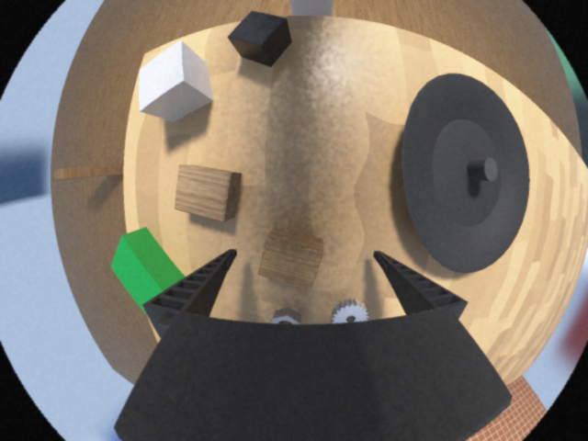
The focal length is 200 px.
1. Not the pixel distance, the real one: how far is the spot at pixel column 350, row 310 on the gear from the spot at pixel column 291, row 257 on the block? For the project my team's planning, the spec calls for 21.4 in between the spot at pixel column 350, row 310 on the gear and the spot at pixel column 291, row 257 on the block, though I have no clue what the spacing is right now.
3.1 in
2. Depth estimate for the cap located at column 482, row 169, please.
4.1 in
